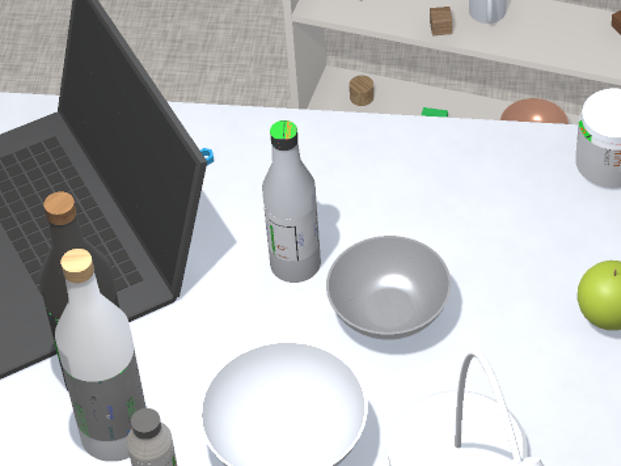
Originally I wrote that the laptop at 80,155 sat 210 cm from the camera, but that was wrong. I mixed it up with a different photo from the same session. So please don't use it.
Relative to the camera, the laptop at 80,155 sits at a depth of 236 cm.
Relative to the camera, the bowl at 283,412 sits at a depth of 211 cm.
